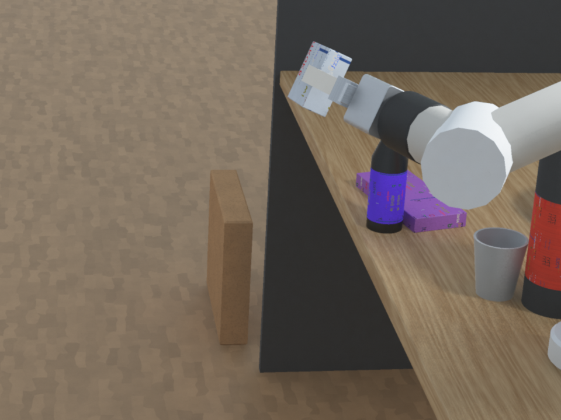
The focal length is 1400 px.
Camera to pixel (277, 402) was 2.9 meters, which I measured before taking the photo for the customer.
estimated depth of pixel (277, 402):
2.9 meters
